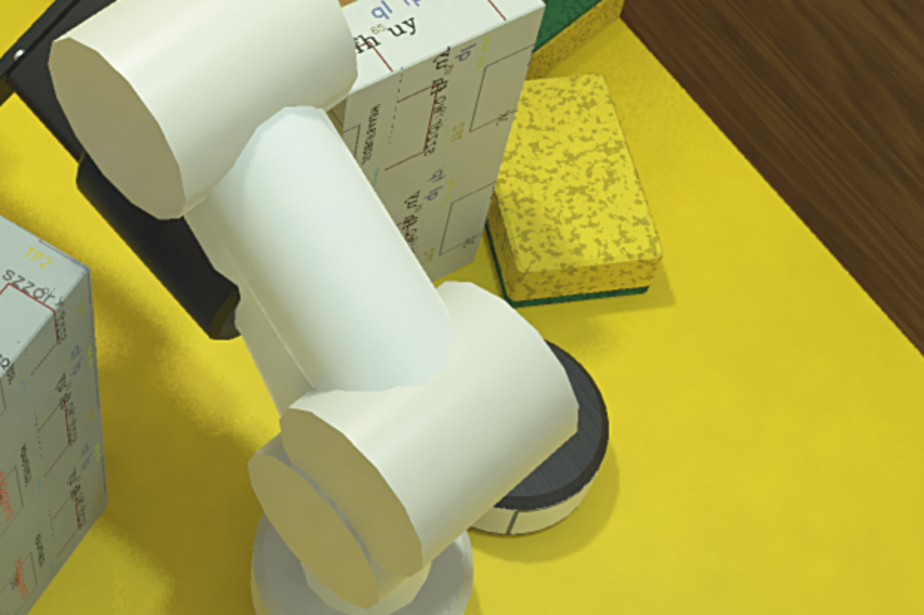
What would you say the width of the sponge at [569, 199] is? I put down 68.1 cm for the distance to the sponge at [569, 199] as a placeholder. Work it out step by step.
Depth ≈ 79.7 cm
Endpoints: (492, 197), (639, 180)
Size in the image = √((639 - 492)² + (197 - 180)²) = 148 px
Focal length ≈ 1710 px
Physical size = depth × size in the image / focal length = 79.7 × 148 / 1710 = 6.9 cm
